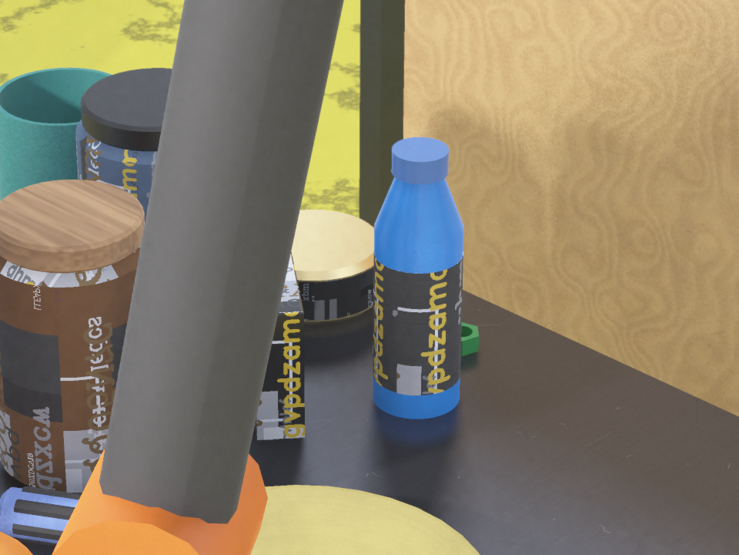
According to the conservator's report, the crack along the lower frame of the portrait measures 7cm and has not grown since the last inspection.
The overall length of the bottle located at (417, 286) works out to 16cm.
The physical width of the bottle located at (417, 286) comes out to 5cm.
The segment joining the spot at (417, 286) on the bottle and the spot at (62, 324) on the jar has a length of 20cm.
